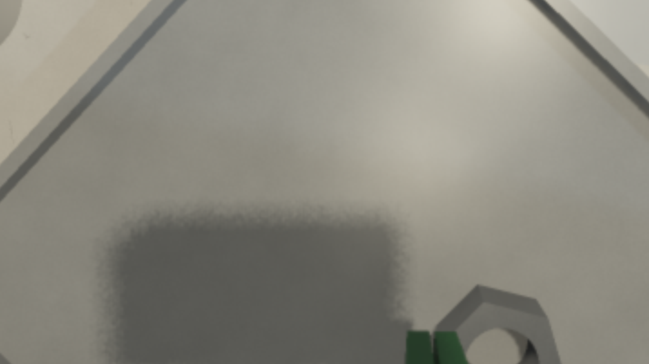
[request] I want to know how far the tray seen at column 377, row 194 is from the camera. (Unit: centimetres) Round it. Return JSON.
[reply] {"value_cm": 18}
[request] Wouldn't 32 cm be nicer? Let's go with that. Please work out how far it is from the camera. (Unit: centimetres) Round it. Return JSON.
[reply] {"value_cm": 18}
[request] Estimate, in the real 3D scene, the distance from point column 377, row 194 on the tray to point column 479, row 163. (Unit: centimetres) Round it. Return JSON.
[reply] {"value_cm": 3}
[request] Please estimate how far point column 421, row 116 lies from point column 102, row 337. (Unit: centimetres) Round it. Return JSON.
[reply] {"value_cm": 12}
